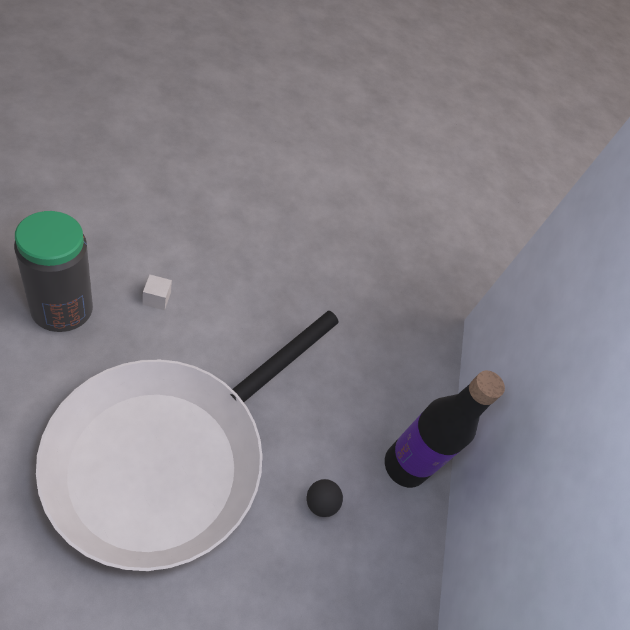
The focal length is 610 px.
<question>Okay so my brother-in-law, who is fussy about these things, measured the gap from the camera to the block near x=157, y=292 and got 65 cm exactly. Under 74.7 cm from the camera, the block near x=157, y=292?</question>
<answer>Yep</answer>
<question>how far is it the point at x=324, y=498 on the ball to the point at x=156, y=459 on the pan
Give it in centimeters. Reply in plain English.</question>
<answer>The Euclidean distance from the point at x=324, y=498 on the ball to the point at x=156, y=459 on the pan measures 16.2 cm.</answer>
